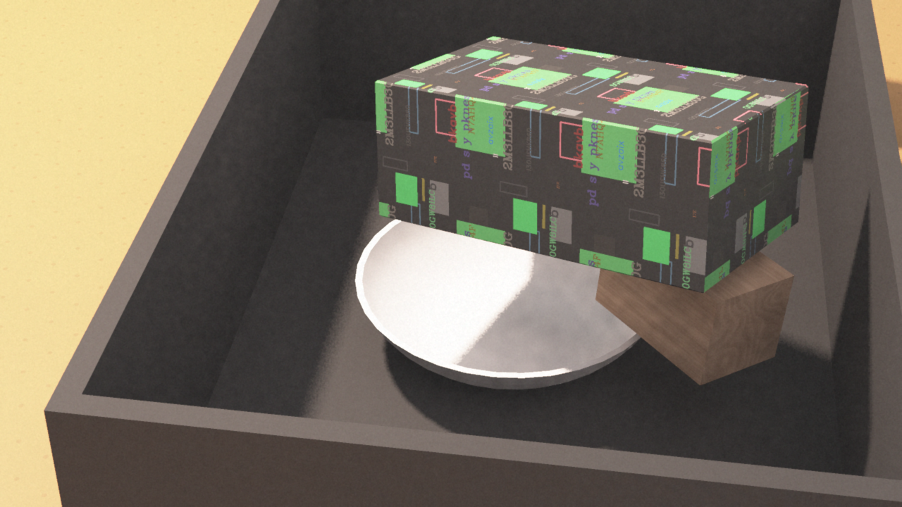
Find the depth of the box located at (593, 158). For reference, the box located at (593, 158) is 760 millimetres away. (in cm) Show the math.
Distance = 76.0 cm (as stated)
So the depth is 76.0 cm.
